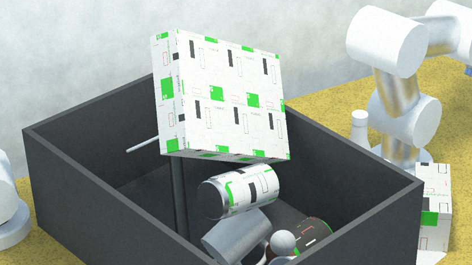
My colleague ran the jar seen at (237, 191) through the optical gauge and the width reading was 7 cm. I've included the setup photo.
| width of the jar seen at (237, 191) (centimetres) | 7 |
